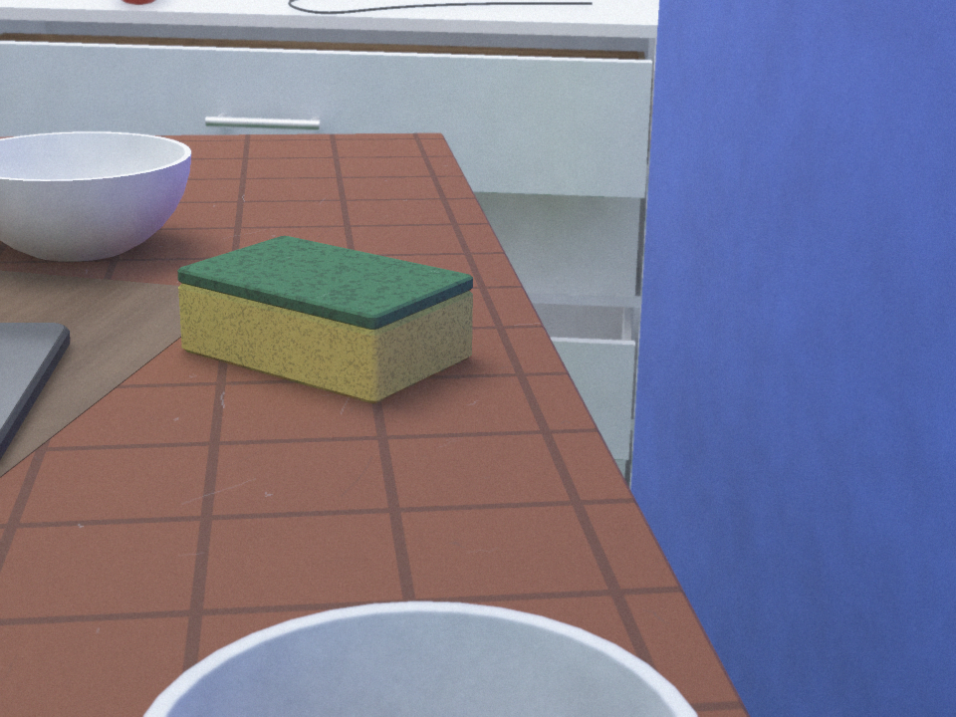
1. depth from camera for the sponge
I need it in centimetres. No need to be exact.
55 centimetres.
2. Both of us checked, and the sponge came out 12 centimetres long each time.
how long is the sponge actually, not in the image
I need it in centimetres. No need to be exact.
12 centimetres.
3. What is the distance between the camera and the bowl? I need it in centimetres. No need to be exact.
68 centimetres.
